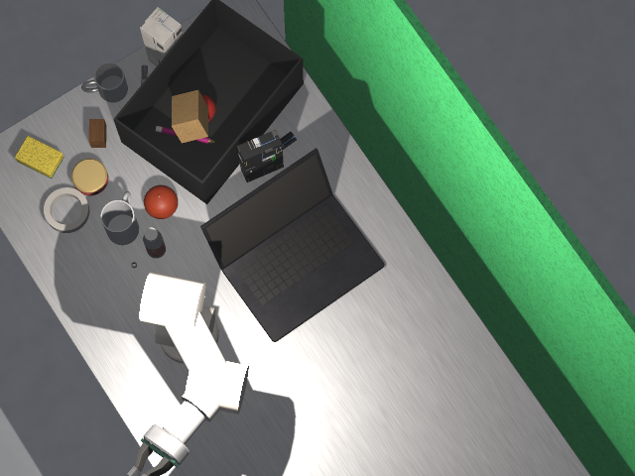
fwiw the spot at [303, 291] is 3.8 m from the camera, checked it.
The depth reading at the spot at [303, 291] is 3.8 m.
